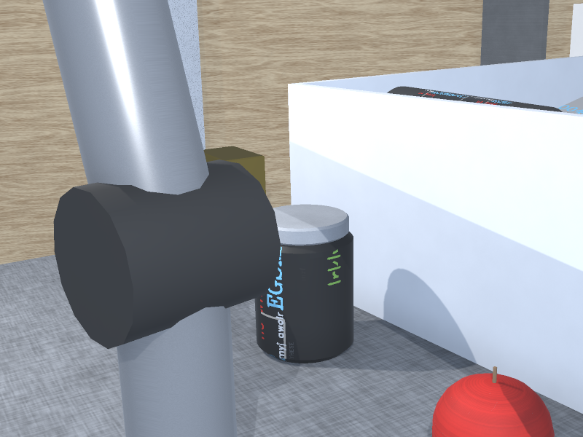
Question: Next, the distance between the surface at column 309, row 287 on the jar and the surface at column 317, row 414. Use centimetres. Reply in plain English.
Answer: ~10.7 centimetres

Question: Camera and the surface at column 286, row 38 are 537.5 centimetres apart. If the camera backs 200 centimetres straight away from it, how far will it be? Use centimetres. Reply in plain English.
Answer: Going by the figure you gave, it's 737.5 centimetres.

